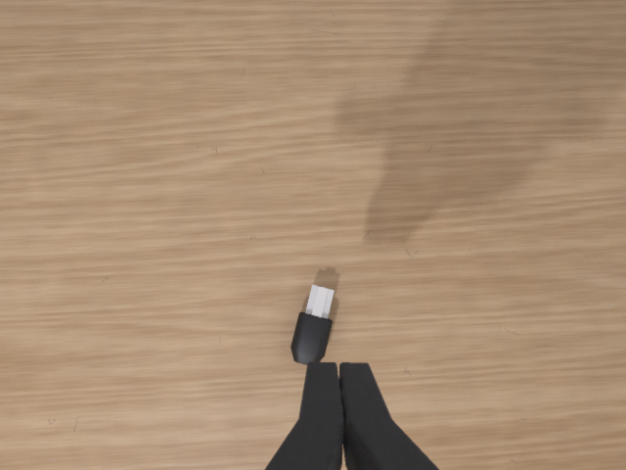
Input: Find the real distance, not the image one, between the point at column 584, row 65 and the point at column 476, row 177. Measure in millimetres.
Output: 101
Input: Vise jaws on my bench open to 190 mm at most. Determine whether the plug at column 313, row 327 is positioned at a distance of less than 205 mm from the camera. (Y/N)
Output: Y
